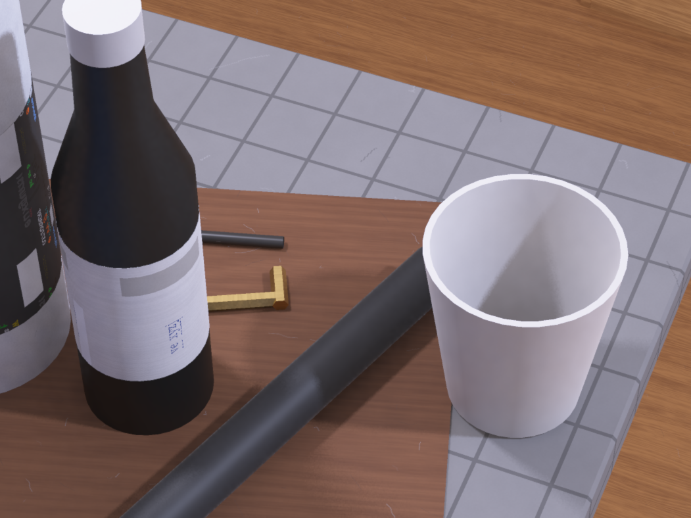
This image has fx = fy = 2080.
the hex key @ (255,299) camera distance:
98.6 centimeters
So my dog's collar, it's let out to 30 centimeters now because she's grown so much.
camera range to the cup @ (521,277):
95.2 centimeters
